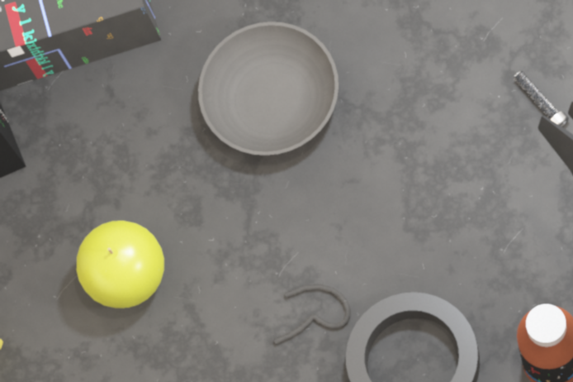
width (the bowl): 0.12 metres.
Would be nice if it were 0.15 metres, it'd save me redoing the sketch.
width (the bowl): 0.12 metres.
